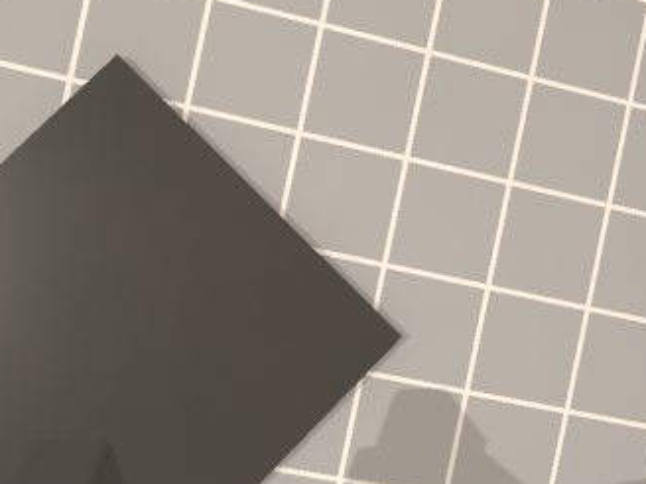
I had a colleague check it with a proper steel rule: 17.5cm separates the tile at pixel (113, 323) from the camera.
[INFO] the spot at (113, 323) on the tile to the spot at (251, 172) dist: 4.4cm
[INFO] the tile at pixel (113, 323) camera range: 17.5cm
